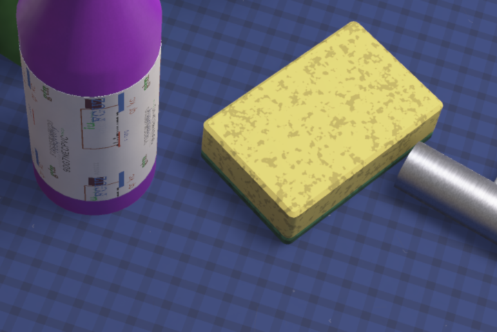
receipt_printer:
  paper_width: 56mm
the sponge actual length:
109mm
